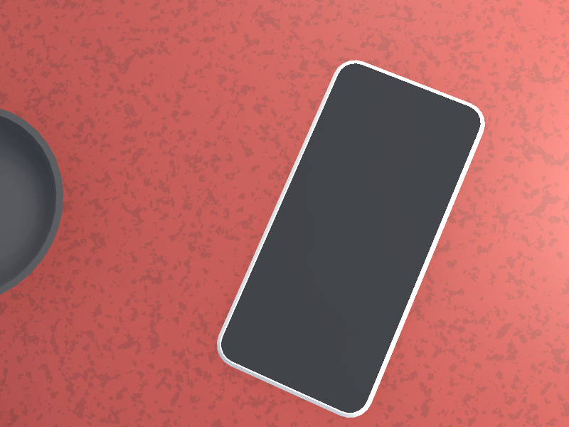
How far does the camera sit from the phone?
33.8 cm

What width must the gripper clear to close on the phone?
6.9 cm

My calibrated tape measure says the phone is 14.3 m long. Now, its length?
Roughly 14.3 cm. The 14.3 m figure must have the wrong number or unit.

